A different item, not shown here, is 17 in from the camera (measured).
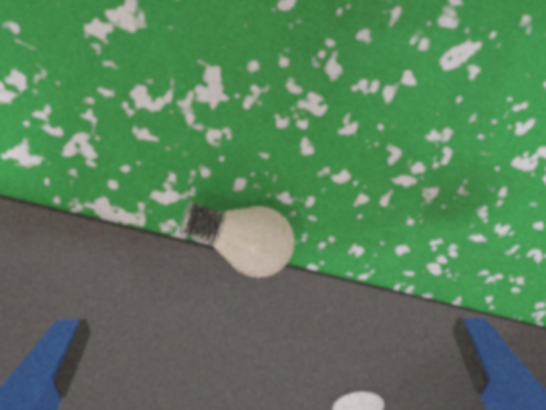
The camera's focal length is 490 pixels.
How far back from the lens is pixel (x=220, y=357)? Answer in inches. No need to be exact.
around 8 in
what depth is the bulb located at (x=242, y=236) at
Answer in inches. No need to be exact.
around 6 in
